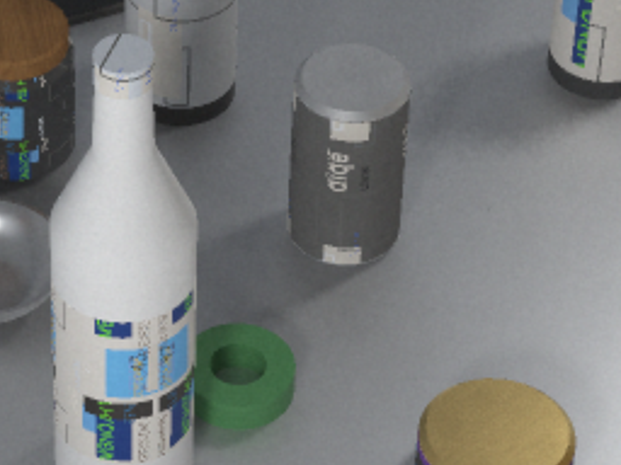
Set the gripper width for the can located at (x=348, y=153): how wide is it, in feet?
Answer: 0.2 ft
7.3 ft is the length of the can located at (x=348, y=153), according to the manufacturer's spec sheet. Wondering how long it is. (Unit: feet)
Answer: That 7.3 ft doesn't fit this picture. I'd estimate 0.4 ft.
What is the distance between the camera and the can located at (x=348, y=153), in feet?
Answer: 6.1 ft
